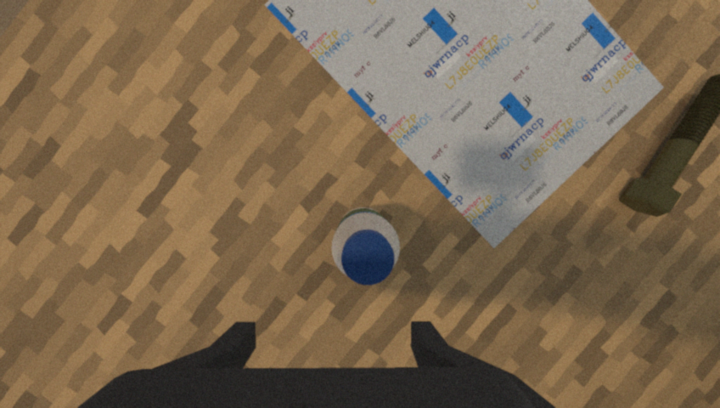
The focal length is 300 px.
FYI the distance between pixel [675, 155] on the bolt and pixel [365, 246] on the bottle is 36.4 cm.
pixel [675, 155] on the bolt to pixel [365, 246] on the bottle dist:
36.4 cm.
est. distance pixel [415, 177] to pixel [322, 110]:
13.3 cm.
